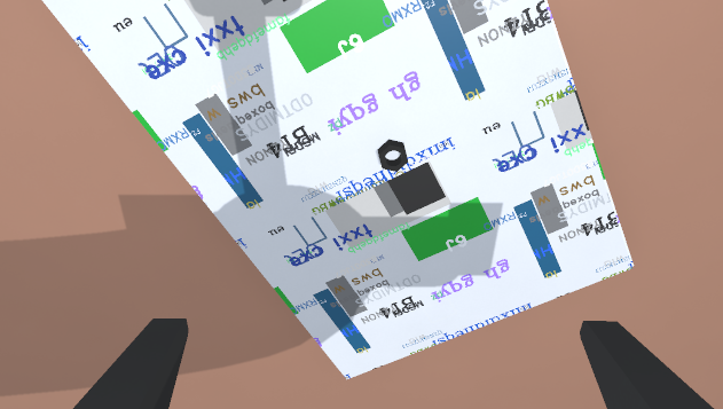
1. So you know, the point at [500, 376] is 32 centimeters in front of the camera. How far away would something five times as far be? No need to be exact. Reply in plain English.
Going by the figure you gave, it's 160 centimeters.
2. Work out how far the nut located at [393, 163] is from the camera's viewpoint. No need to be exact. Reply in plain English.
The camera sees the nut located at [393, 163] at a depth of 23 centimeters.
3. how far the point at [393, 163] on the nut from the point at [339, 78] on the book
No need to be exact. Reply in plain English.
Going straight from the point at [393, 163] on the nut to the point at [339, 78] on the book covers 4 centimeters.
